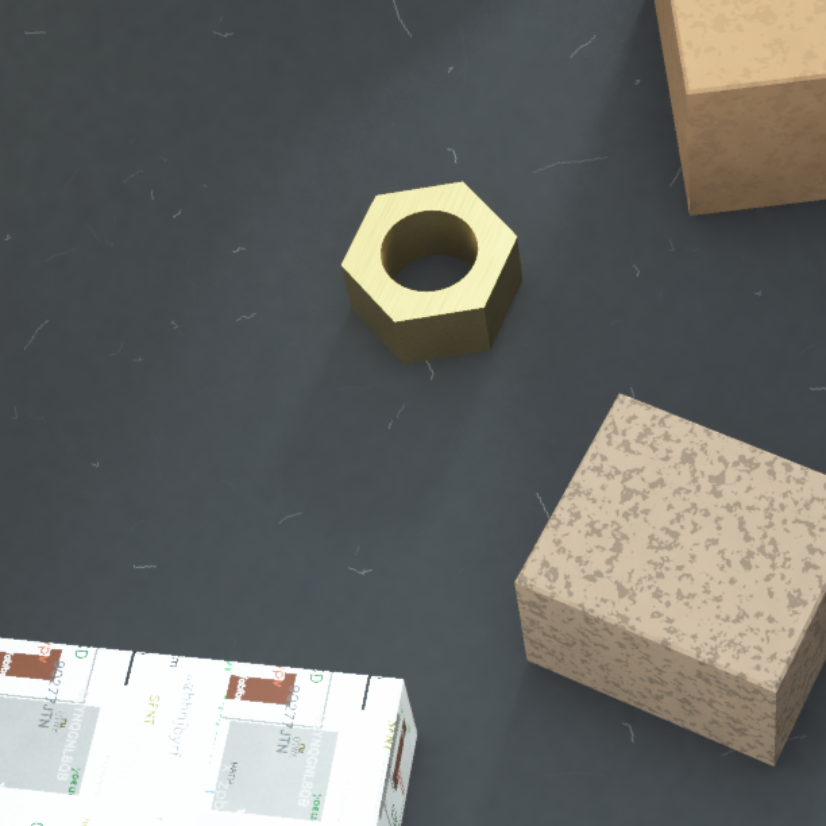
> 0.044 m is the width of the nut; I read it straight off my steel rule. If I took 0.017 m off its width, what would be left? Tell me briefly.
That comes to 0.027 m.
